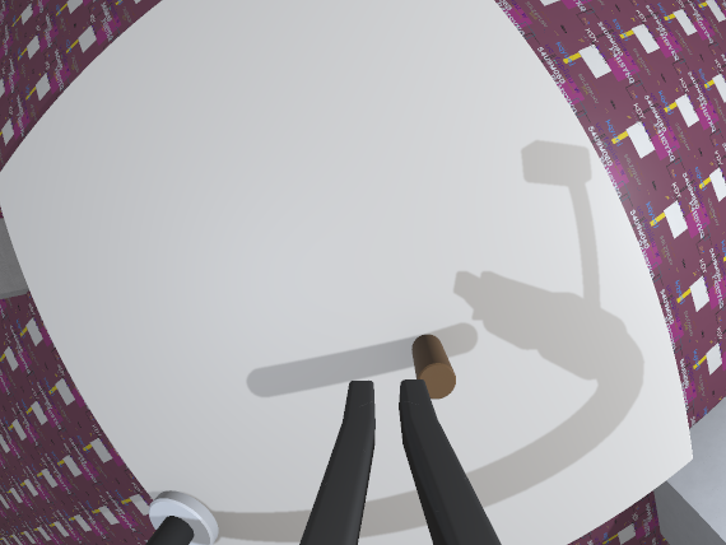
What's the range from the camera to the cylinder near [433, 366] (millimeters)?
249
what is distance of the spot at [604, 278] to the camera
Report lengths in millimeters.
309
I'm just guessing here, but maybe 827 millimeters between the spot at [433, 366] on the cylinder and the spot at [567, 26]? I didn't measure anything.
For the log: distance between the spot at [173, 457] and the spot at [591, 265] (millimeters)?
474
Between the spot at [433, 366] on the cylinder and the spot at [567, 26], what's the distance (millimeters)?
1273
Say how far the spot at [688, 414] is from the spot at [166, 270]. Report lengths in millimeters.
1695
